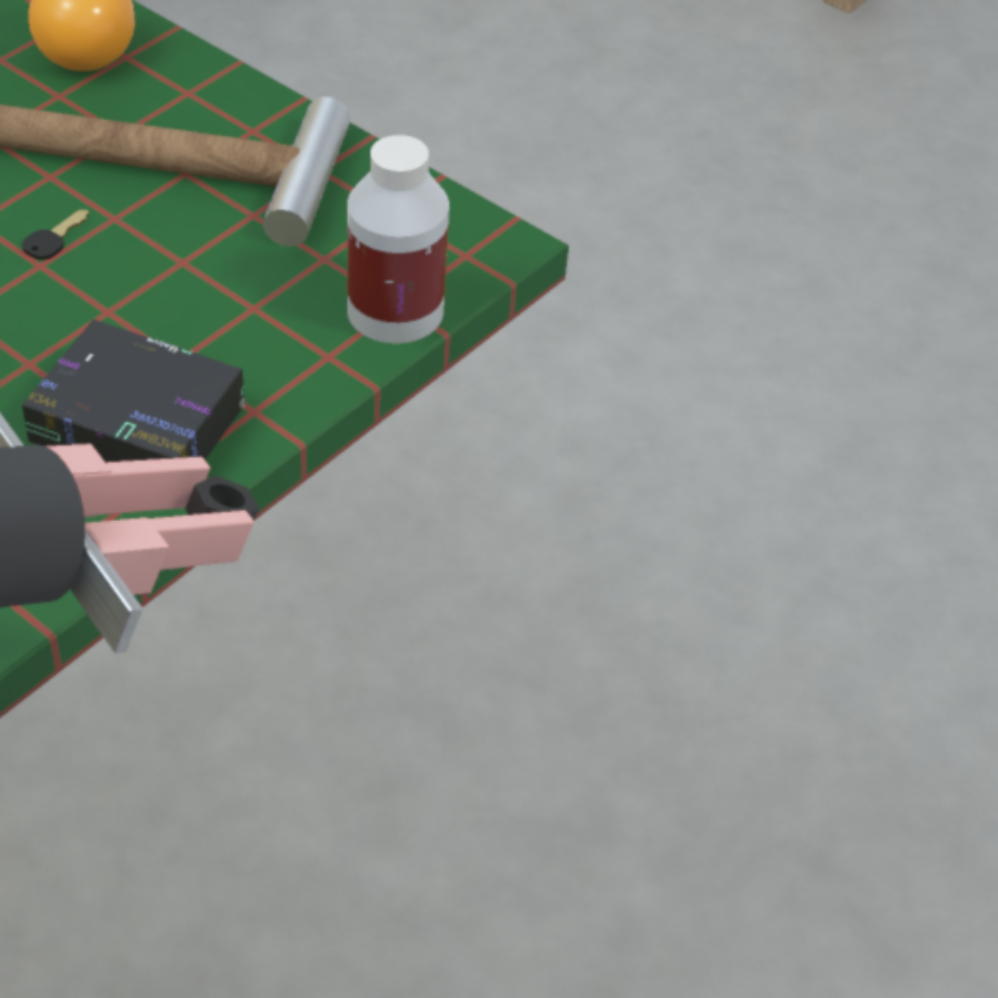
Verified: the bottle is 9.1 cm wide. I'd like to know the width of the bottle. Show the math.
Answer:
Real span ≈ 9.1 cm (from the question)
No estimate is needed, so the answer is 9.1 cm.
